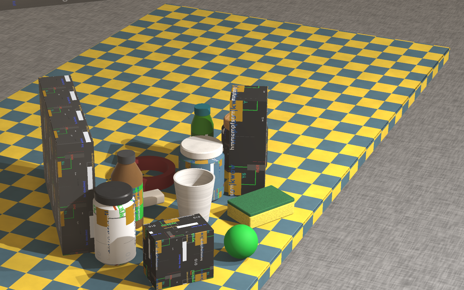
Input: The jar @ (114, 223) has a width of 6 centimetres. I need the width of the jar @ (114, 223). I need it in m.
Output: 0.06
